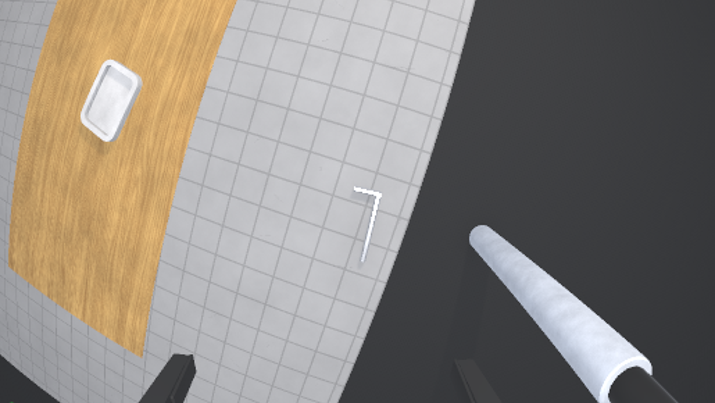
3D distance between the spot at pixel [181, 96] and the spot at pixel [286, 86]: 0.13m
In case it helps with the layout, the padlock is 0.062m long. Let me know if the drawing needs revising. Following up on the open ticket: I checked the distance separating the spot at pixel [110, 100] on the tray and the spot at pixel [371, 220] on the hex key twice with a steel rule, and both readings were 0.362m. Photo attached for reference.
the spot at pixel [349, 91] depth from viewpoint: 0.398m
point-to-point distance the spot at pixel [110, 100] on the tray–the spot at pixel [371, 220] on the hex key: 0.362m
